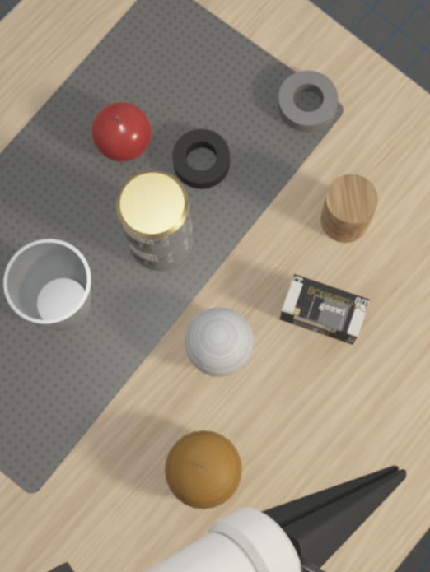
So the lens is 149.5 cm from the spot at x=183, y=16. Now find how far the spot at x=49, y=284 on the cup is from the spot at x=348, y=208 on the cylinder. 40.5 cm.
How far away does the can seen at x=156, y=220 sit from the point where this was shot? 125.4 cm.
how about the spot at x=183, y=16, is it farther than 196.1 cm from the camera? No.
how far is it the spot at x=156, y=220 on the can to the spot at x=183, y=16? 39 cm.
